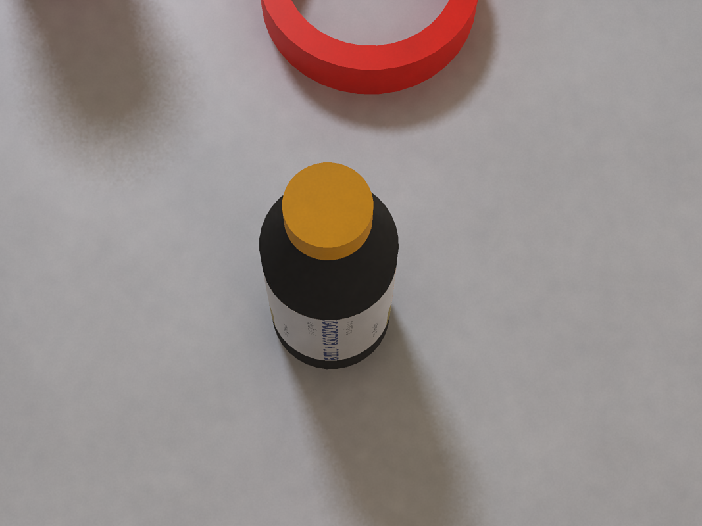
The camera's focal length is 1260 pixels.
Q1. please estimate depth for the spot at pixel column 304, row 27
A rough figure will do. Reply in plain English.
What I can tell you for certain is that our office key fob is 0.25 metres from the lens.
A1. Seen from the camera, the spot at pixel column 304, row 27 lies at a depth of 0.55 metres.

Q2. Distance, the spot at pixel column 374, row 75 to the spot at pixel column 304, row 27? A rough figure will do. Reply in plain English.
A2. Between the spot at pixel column 374, row 75 and the spot at pixel column 304, row 27, the distance is 0.04 metres.

